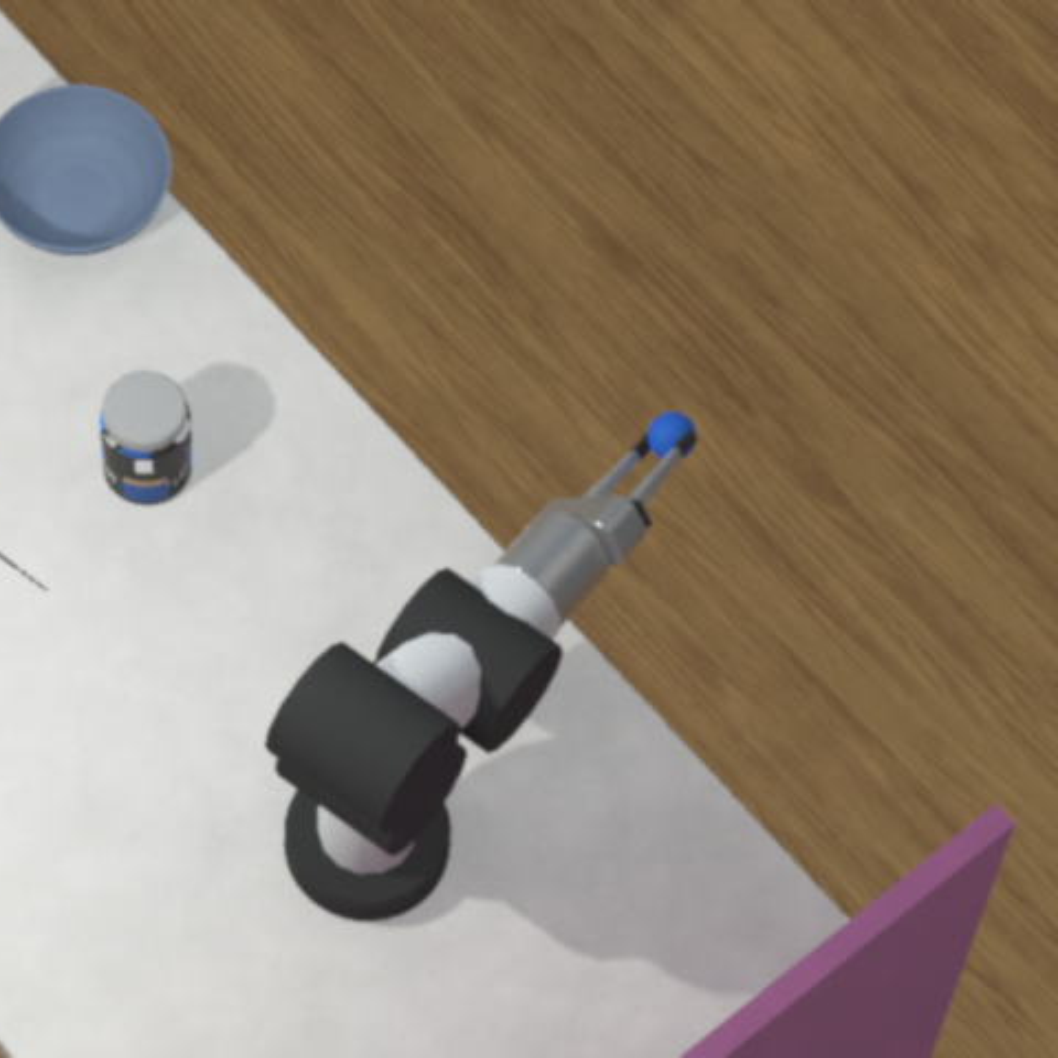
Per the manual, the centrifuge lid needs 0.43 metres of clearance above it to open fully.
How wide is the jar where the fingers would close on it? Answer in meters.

0.07 metres.

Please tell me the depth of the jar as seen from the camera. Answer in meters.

3.8 metres.

